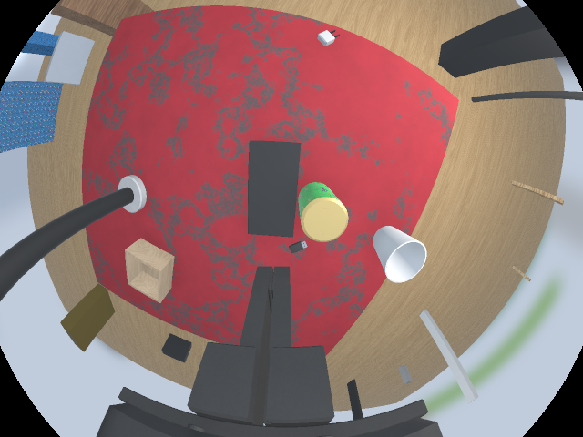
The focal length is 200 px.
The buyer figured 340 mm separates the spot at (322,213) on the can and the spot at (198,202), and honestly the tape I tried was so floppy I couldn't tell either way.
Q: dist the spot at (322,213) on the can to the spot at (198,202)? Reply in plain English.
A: In the real scene, the spot at (322,213) on the can and the spot at (198,202) are separated by 265 mm, point to point.
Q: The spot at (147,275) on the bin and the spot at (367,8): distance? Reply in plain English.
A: As the crow flies, the spot at (147,275) on the bin to the spot at (367,8) is 1926 mm.
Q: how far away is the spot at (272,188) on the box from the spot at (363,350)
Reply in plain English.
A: As the crow flies, the spot at (272,188) on the box to the spot at (363,350) is 2375 mm.
